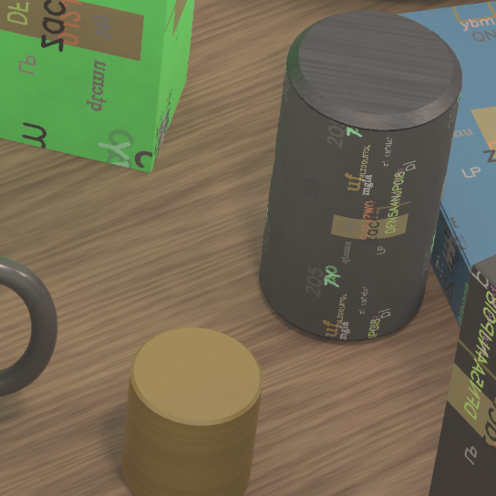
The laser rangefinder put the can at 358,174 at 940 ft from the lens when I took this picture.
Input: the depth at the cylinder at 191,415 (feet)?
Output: Maybe 4.1 ft.
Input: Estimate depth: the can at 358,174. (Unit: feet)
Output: I think there's been a mix-up: it looks like 4.2 ft, not 940 ft.
